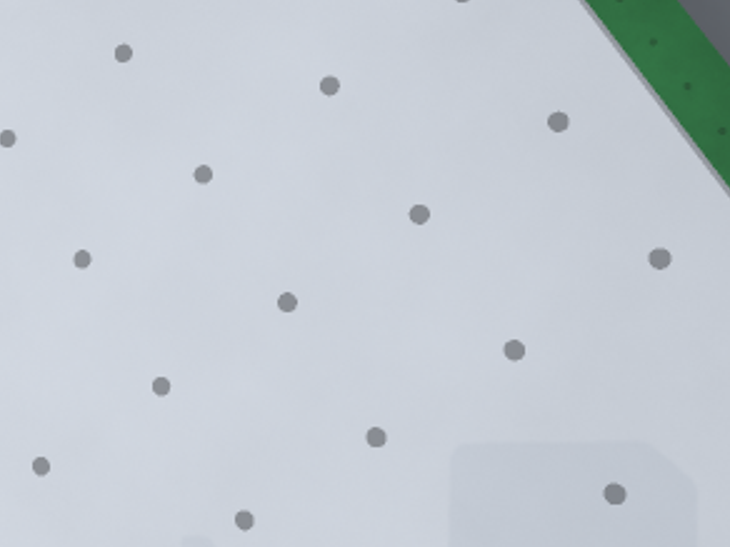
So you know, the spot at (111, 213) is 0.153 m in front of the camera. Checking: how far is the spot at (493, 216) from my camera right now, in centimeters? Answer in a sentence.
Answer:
The camera depth at the spot at (493, 216) is 15 cm.
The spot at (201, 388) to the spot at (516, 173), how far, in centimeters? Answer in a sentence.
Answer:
The vector from the spot at (201, 388) to the spot at (516, 173) has a length of 6.9 cm.
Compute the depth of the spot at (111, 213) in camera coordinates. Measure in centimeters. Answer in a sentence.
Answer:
The camera sees the spot at (111, 213) at a depth of 15.3 cm.
